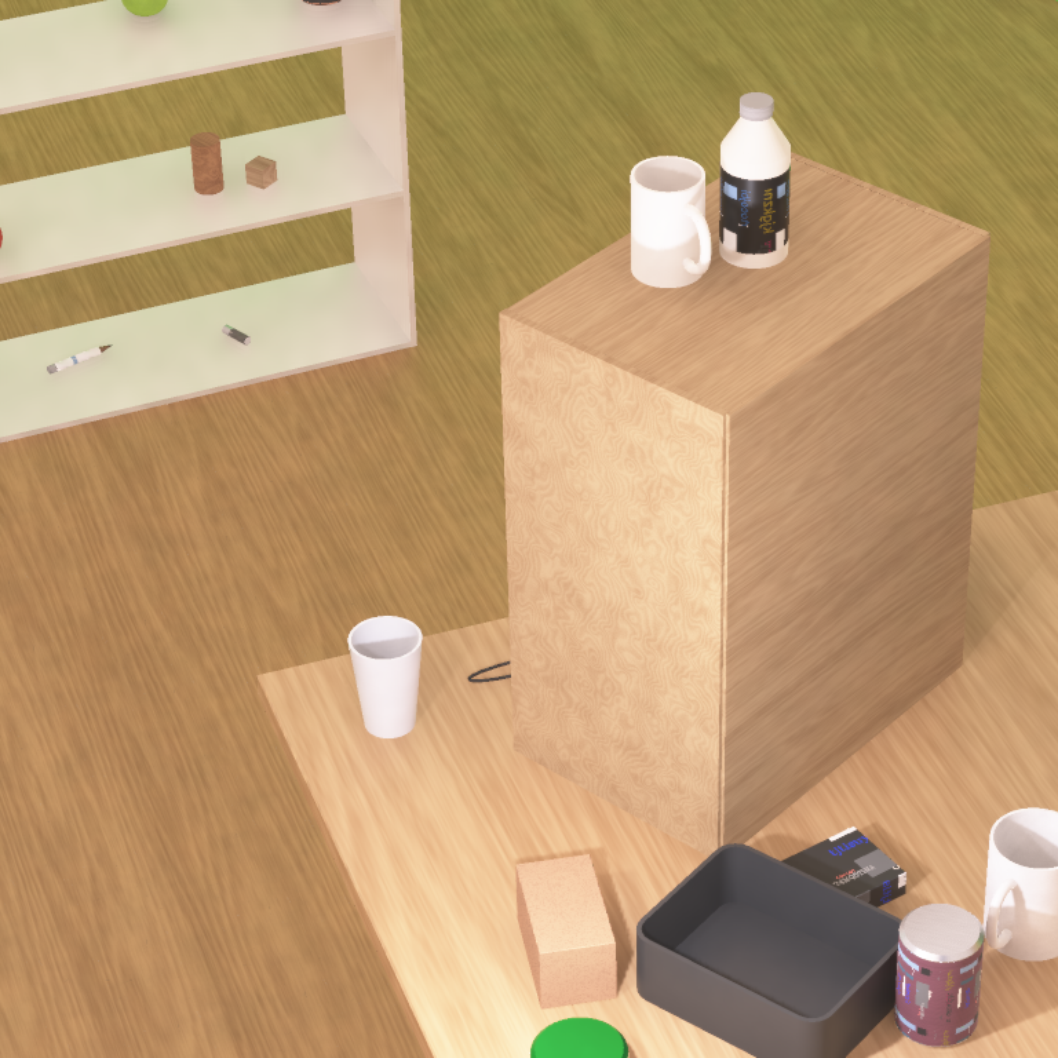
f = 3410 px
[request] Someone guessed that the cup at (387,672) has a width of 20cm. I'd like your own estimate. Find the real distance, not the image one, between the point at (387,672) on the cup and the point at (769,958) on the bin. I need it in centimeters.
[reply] approximately 48cm
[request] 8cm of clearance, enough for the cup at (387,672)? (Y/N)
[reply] Y
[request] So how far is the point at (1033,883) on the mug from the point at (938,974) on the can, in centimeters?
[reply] approximately 15cm
